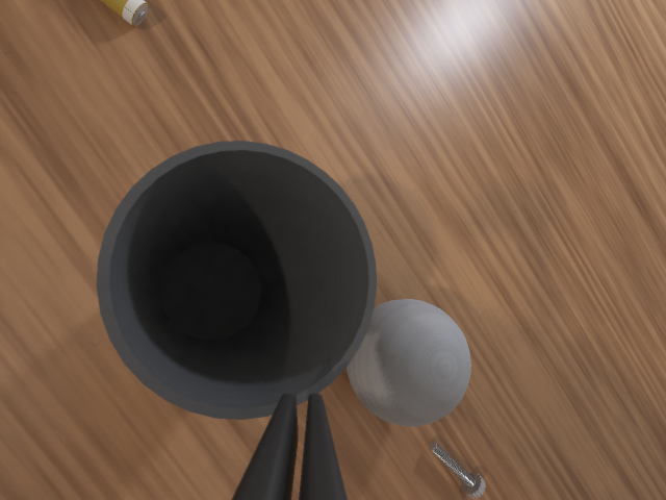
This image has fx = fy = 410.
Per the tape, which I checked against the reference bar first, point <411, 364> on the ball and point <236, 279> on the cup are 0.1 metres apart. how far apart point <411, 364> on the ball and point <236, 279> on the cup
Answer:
0.1 metres
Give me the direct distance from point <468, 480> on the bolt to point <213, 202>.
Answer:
approx. 0.225 metres
